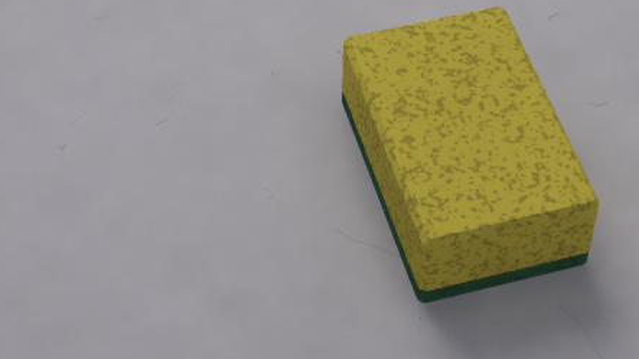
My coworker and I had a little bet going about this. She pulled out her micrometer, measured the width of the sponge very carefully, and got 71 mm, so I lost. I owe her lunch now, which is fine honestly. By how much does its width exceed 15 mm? Going by the figure you gave, it's 56 mm.
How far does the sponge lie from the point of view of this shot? The depth is 593 mm.
